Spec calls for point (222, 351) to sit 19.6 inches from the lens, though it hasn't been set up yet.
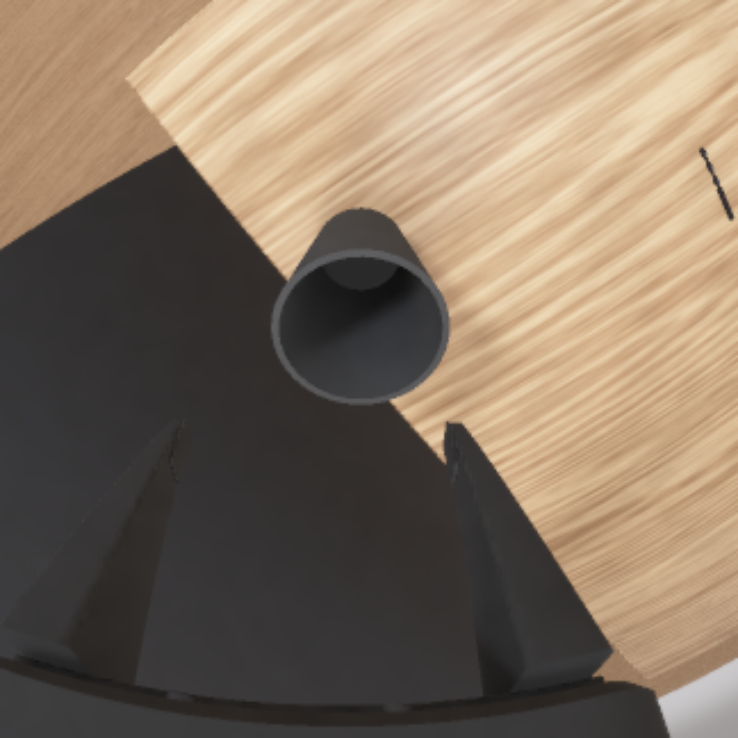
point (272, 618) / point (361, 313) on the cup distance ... 15.1 inches.
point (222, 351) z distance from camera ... 26.8 inches.
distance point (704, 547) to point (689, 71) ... 19 inches.
